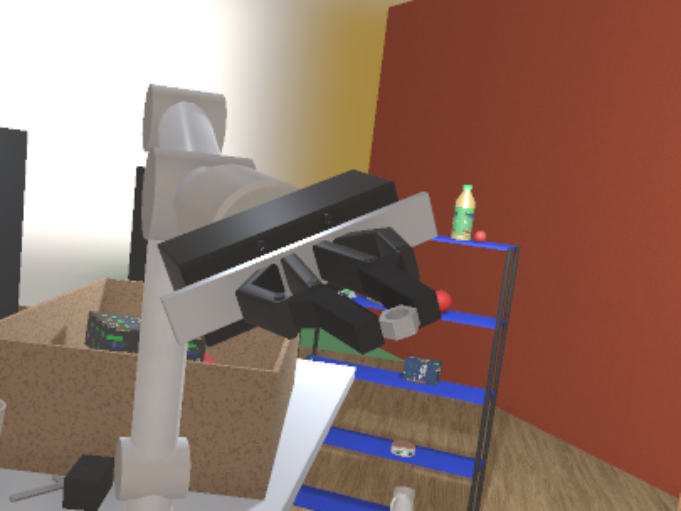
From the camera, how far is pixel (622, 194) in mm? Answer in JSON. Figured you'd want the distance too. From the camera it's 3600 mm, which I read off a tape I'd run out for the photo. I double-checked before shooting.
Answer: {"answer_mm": 3600}
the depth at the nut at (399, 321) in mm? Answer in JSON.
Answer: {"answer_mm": 259}
